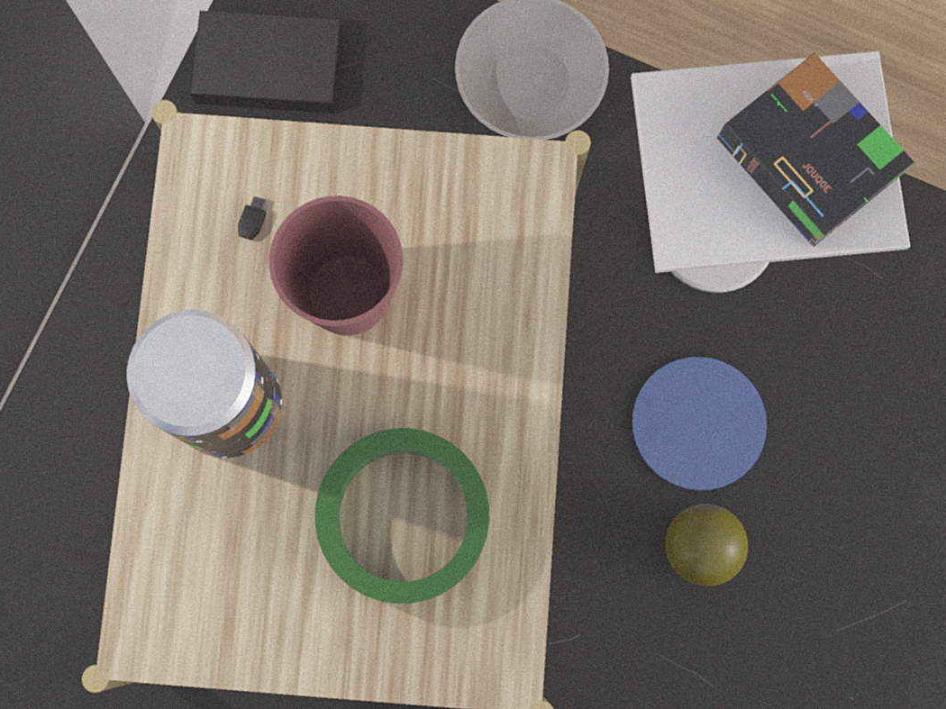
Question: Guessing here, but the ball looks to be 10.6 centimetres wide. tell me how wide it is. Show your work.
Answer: Distance ≈ 92.9 cm
Opposite edges: (666, 545), (747, 545)
Apparent size = 747 - 666 = 81 px
Focal length ≈ 1360 px
Actual size = distance * apparent size / focal length = 92.9 * 81 / 1360 = 5.5 cm
